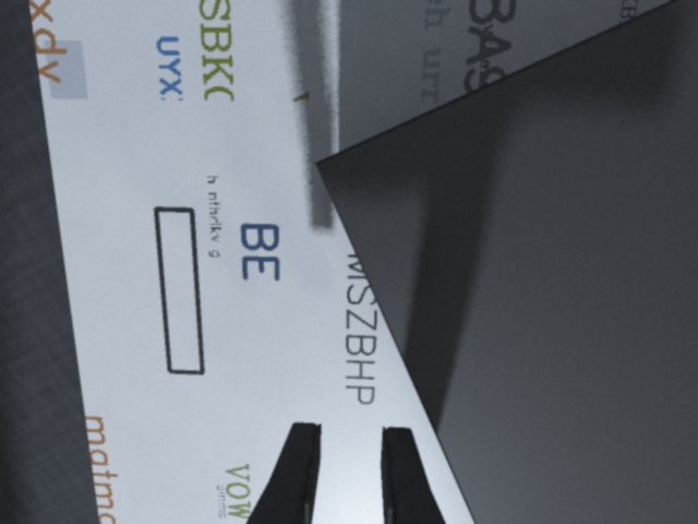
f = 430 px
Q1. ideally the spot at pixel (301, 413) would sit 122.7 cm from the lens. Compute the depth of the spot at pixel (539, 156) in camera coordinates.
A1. approx. 9.1 cm

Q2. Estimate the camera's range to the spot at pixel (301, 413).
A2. approx. 18.1 cm

